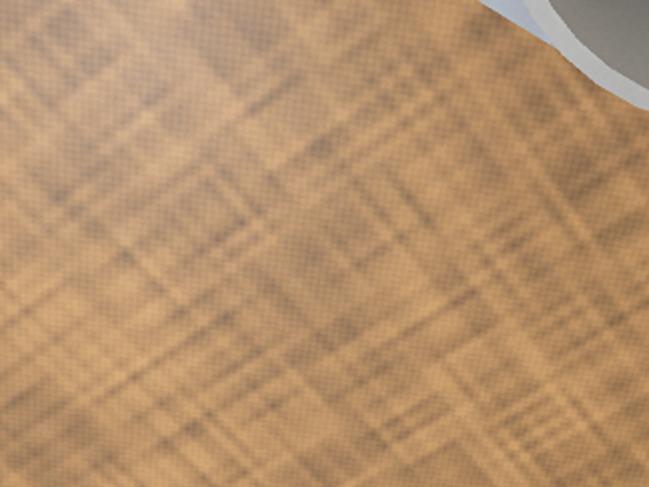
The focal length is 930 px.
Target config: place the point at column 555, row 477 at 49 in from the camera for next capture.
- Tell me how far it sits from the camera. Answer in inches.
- 11.7 in.
